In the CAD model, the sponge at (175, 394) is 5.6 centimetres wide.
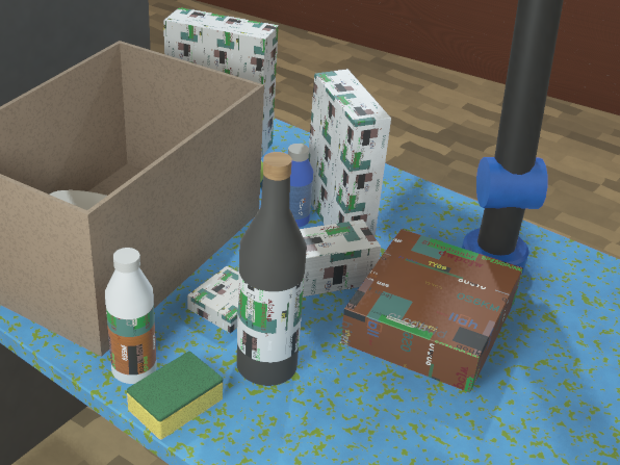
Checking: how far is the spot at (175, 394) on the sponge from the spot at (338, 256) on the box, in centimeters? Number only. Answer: 24.9
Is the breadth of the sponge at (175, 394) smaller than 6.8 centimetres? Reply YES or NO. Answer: YES.
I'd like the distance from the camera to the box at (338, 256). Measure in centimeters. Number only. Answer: 96.5
